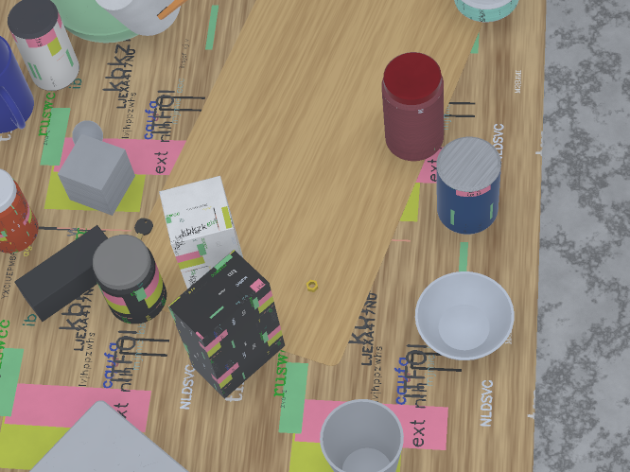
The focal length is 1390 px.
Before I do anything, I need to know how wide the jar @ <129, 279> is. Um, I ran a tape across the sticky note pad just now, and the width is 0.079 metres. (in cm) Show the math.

Depth ≈ 162.0 cm
Endpoints: (102, 292), (156, 265)
Size in pixels = √((156 - 102)² + (292 - 265)²) = 60 px
Real size = depth × size in pixels / focal length = 162.0 × 60 / 1390 = 7.0 cm
